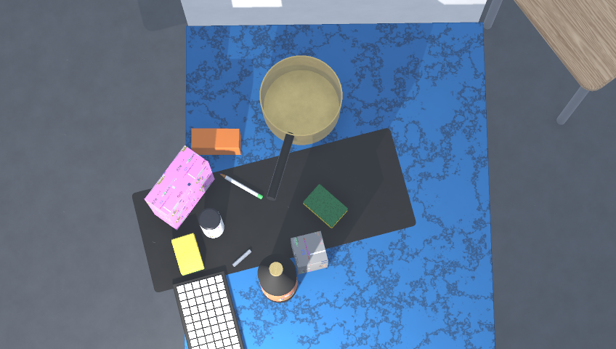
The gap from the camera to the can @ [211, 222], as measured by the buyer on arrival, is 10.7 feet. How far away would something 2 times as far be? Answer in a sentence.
It works out to 21.4 feet.

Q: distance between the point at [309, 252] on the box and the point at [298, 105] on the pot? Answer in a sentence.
It comes to 1.3 feet.

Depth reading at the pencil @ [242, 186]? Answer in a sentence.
That's 11.2 feet.

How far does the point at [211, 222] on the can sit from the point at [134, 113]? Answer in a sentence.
I get 3.8 feet.

